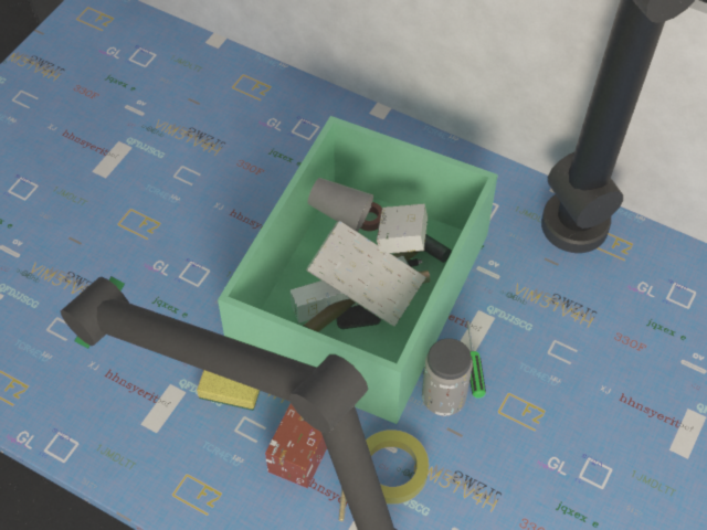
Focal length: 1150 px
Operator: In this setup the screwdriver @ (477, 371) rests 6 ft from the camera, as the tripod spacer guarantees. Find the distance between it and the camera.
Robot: 6 ft.
